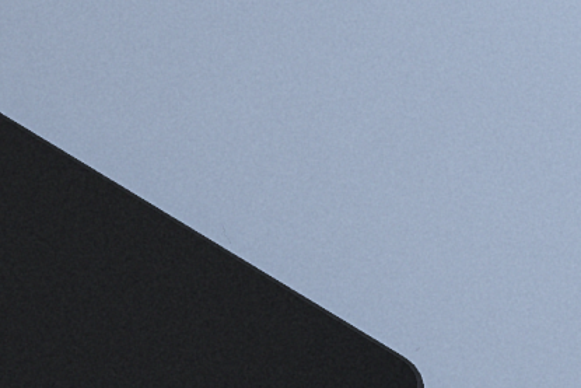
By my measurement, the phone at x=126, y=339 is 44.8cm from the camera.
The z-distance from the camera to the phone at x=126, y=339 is 44.8cm.
